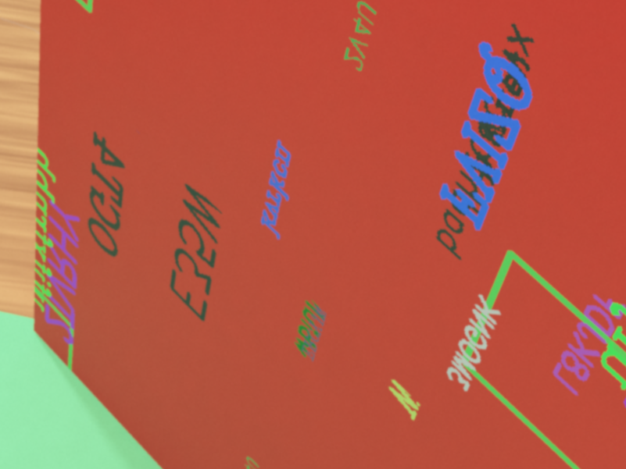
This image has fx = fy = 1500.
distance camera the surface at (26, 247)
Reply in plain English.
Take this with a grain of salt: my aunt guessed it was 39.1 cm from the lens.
I'd estimate 48.4 cm.
